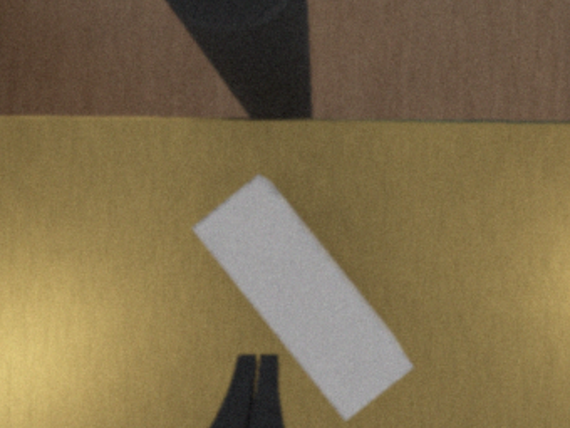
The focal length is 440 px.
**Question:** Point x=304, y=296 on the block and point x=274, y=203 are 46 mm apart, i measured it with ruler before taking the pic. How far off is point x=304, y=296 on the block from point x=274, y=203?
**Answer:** 46 mm

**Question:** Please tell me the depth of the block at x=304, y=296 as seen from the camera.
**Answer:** ~208 mm

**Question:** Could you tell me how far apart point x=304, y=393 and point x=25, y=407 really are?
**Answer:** ~174 mm

